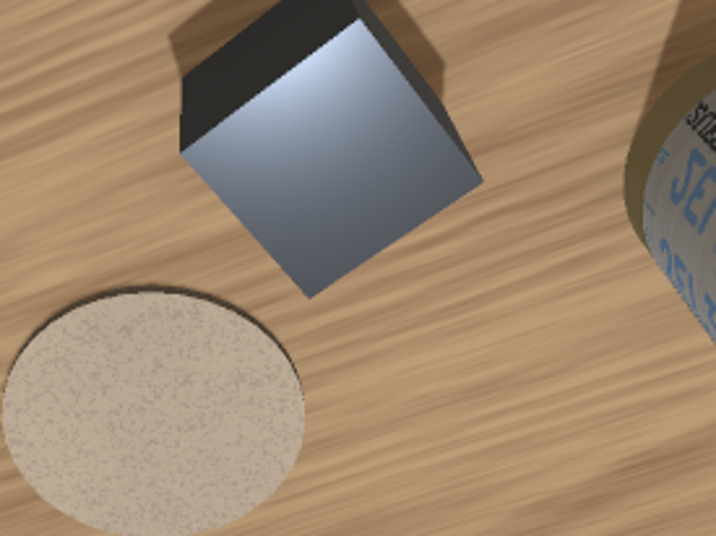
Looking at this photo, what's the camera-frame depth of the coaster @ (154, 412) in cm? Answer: around 32.8 centimetres
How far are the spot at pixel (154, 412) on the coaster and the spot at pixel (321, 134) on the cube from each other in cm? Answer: around 11.7 centimetres
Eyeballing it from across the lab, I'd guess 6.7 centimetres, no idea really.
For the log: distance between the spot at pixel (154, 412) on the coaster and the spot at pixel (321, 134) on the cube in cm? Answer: around 11.7 centimetres
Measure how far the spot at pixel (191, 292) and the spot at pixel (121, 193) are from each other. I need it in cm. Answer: around 3.4 centimetres
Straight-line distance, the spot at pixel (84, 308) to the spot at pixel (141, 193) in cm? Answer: around 3.6 centimetres
